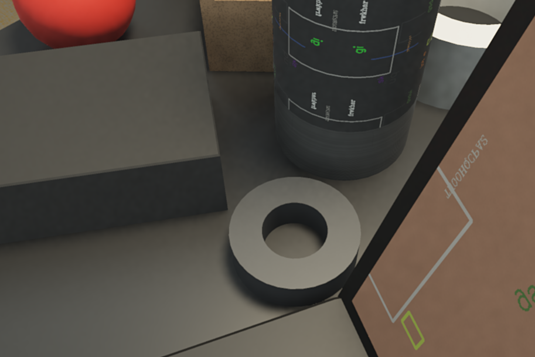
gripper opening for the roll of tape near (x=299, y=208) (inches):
2.4
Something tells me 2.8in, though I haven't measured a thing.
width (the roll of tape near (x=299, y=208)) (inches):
2.4
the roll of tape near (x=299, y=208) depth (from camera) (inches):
12.5
